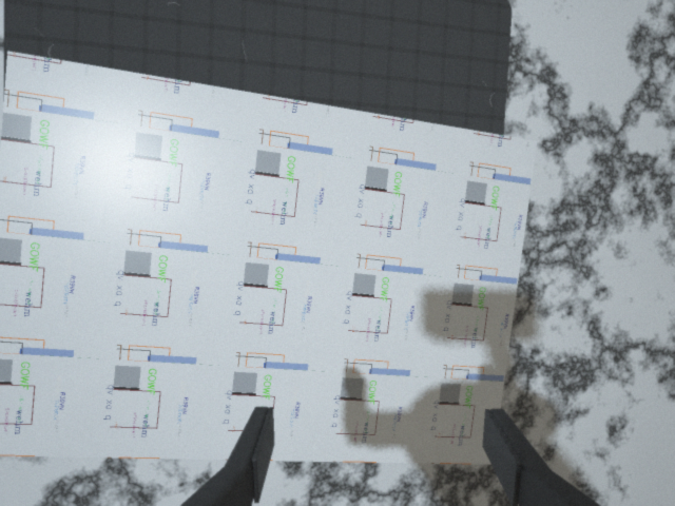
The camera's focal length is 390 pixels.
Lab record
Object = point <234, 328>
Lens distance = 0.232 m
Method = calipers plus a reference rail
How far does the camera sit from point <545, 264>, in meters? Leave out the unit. 0.264
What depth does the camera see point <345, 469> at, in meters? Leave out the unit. 0.251
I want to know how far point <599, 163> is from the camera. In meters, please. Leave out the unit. 0.266
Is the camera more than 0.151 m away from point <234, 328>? Yes
